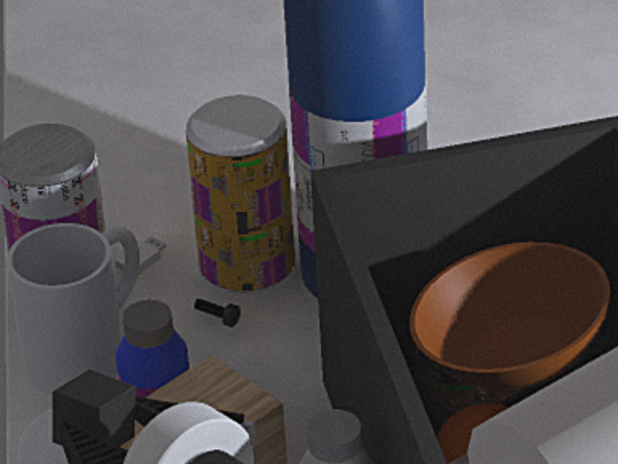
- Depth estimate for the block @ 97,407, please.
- About 4.6 ft.
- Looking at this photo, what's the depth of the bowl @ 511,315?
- About 4.9 ft.
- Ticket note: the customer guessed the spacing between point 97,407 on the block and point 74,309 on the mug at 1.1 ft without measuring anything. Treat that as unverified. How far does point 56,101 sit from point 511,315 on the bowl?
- About 1.6 ft.
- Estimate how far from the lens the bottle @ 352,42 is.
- About 5 ft.
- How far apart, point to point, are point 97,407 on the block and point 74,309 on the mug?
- About 0.6 ft.
